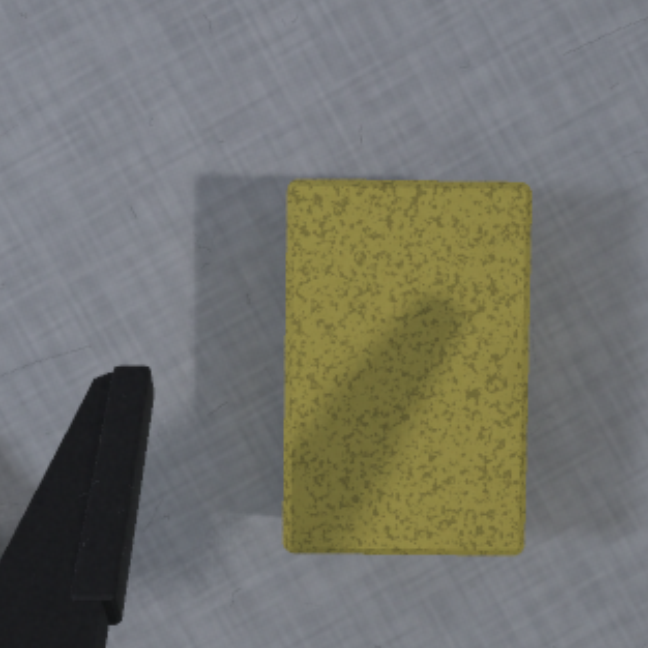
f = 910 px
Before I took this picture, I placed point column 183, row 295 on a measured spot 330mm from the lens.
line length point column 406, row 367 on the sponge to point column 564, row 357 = 78mm
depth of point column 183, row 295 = 330mm
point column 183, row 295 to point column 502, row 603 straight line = 163mm
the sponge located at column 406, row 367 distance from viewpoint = 285mm
